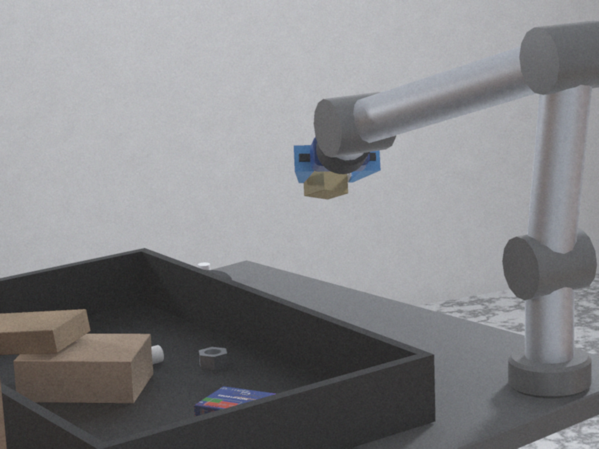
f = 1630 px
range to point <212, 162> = 4.8 m.
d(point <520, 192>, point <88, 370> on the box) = 3.6 m.
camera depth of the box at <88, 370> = 1.8 m.
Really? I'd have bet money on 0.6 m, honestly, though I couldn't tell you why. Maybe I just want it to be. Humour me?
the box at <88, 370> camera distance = 1.8 m.
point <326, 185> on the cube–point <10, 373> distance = 0.5 m.
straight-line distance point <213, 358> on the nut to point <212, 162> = 2.9 m.
